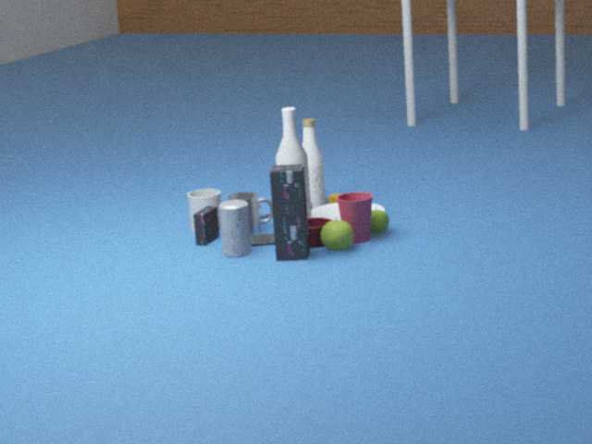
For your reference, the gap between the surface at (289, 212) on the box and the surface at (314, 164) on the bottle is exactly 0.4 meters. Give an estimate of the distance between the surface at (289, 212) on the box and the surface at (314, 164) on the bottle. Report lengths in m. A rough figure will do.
0.4 meters
